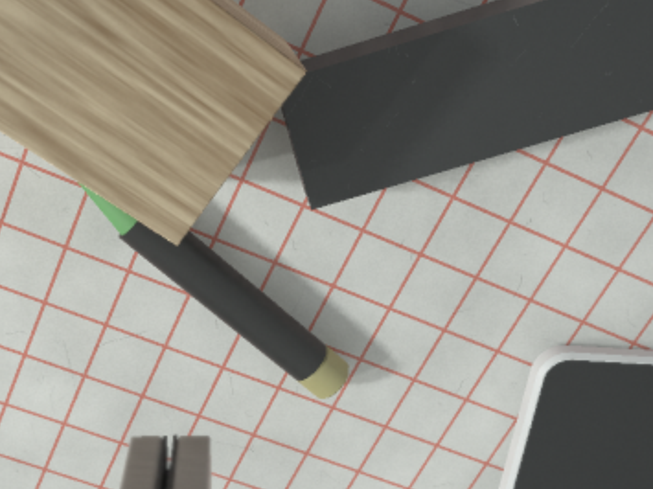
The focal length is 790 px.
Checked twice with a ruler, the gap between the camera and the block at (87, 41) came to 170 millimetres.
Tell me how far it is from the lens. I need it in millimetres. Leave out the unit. 170
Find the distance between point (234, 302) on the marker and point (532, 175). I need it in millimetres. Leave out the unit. 101
